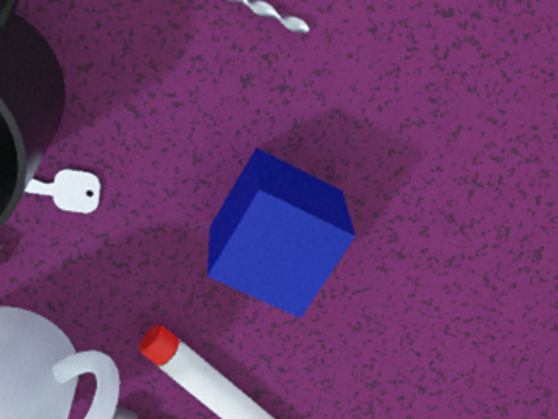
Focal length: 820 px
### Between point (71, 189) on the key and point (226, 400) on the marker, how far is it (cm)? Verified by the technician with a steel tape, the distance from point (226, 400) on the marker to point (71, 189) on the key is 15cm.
15

